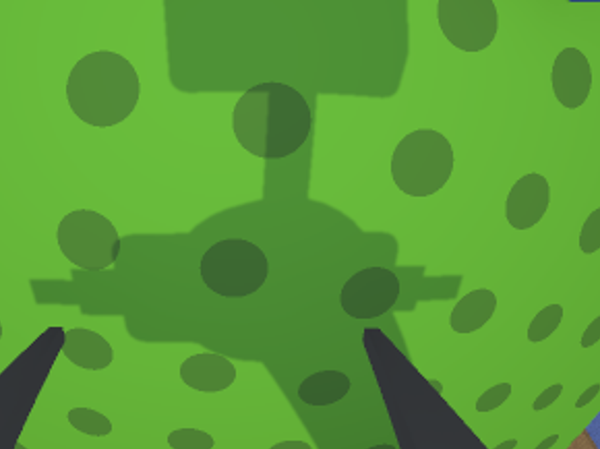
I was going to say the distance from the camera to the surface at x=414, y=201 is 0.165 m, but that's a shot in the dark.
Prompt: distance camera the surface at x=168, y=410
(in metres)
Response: 0.172 m

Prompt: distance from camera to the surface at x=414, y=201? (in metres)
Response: 0.143 m

